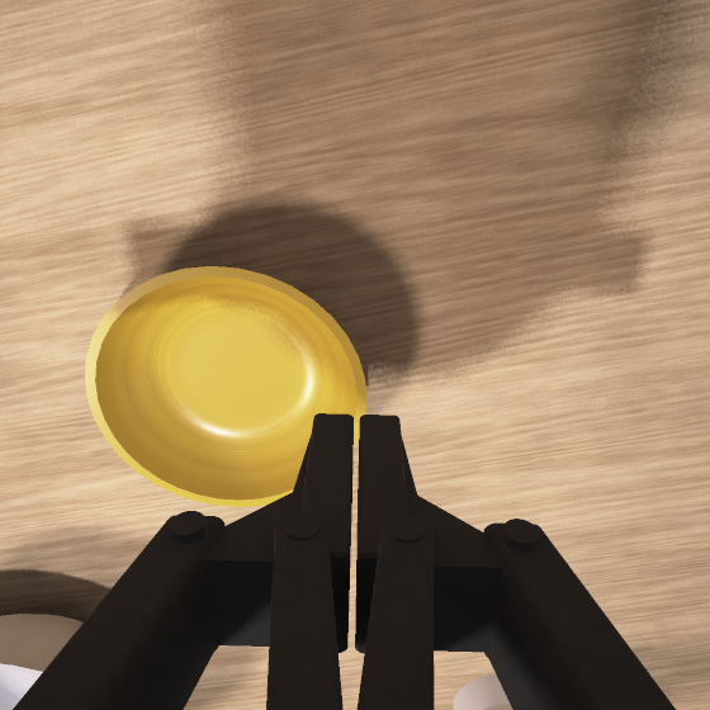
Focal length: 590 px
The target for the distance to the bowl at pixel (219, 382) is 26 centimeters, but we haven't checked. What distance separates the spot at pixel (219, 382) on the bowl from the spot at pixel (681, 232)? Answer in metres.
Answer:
Around 0.151 meters.
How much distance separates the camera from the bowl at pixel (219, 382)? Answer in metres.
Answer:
Approximately 0.195 meters.
